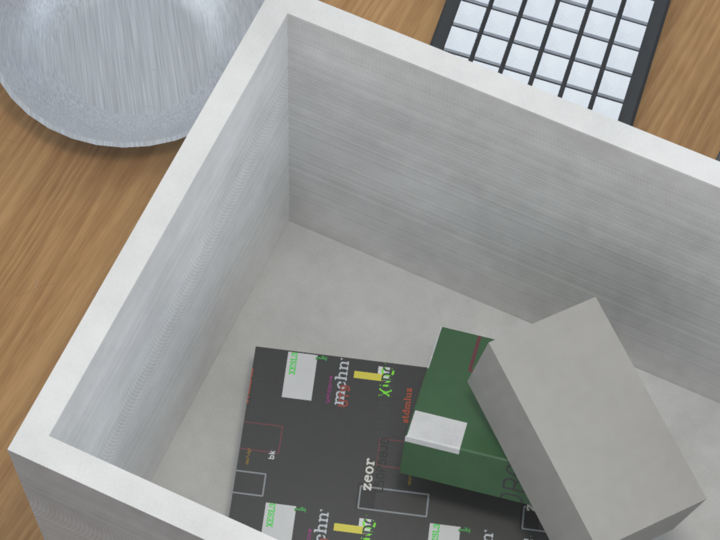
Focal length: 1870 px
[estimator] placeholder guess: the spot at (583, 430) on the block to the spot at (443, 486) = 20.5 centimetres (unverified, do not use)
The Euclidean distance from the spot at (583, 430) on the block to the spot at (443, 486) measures 13 centimetres.
